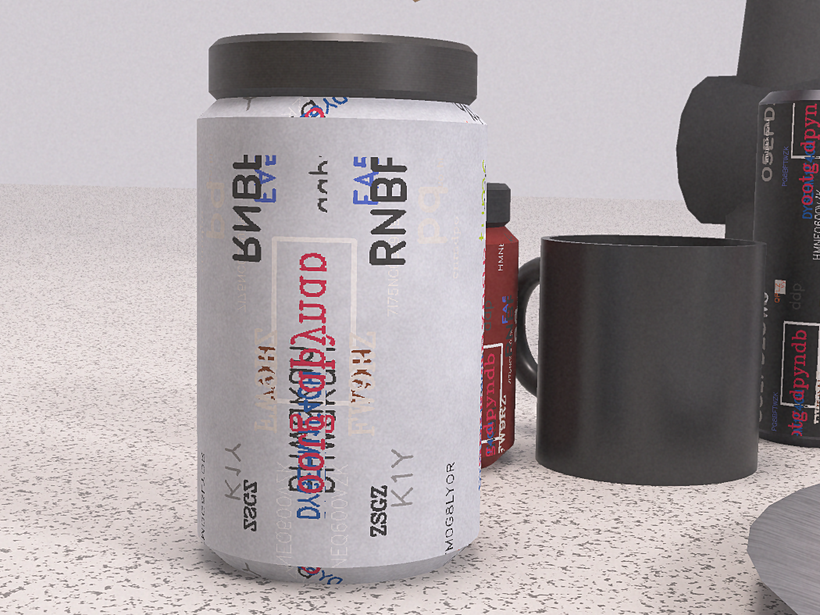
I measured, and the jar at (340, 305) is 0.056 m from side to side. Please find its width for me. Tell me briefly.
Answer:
0.056 m wide.
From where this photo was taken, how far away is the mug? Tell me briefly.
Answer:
It's 0.343 m away.
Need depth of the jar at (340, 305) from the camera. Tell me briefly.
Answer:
It's 0.25 m away.
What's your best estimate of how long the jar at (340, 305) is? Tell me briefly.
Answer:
0.103 m.
